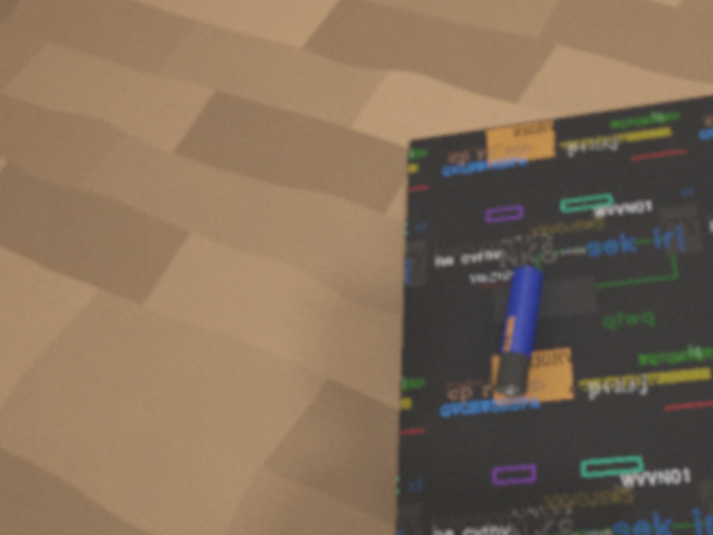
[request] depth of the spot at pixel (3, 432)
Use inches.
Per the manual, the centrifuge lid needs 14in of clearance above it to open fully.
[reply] 14
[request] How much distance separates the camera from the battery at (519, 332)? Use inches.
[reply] 9.4
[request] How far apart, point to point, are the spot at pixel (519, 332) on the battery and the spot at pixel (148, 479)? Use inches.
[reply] 6.6
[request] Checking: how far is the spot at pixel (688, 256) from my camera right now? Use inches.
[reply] 9.5
